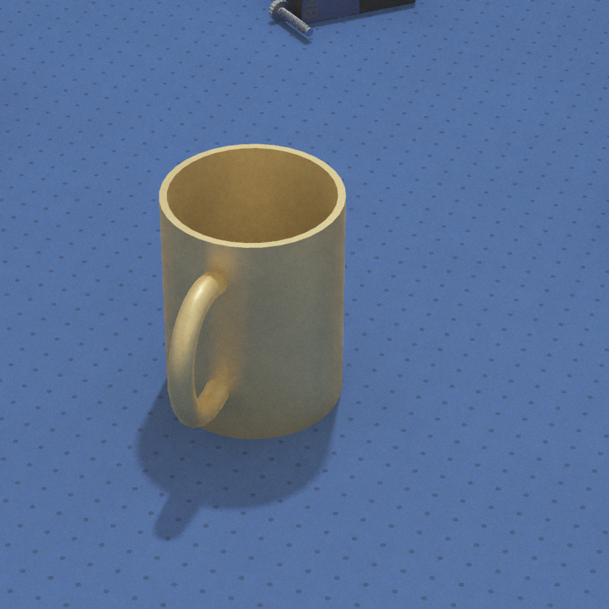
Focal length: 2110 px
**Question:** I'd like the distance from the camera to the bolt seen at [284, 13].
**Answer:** about 110.7 cm

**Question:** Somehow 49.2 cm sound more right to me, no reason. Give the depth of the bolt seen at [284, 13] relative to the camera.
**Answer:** about 110.7 cm

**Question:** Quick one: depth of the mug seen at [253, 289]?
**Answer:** about 79.7 cm

